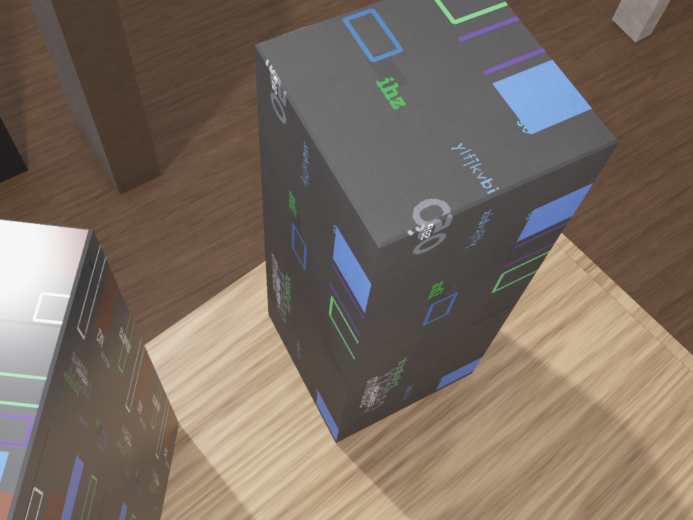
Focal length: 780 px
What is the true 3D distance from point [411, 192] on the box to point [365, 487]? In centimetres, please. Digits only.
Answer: 19.1
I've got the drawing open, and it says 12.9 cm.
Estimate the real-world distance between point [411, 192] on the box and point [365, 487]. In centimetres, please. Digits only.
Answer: 12.9
